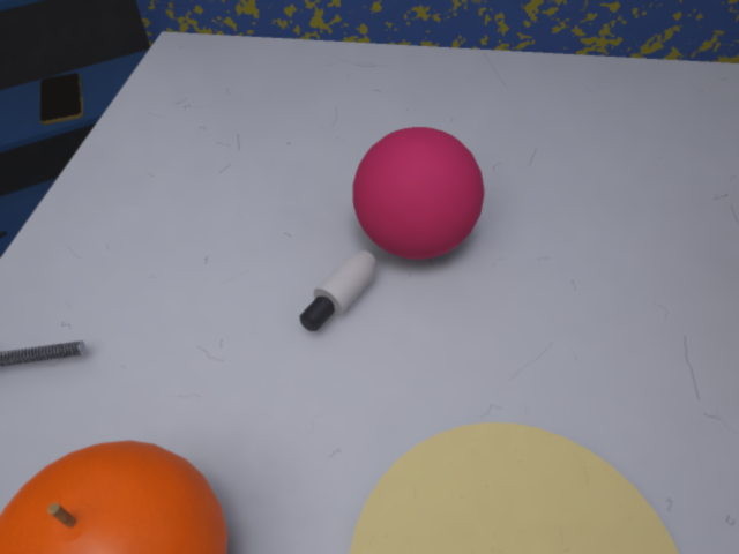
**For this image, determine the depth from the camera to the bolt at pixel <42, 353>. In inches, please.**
Somewhere near 9.1 inches.

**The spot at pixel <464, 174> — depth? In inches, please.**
Close to 9.3 inches.

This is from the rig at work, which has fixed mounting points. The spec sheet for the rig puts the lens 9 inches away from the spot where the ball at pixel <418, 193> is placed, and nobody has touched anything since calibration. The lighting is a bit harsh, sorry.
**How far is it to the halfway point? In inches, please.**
That comes to 4.5 inches.

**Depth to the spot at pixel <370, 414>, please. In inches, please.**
8.7 inches from the camera.

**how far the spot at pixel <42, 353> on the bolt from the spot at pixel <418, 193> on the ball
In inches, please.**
Straight line: 6.2 inches.

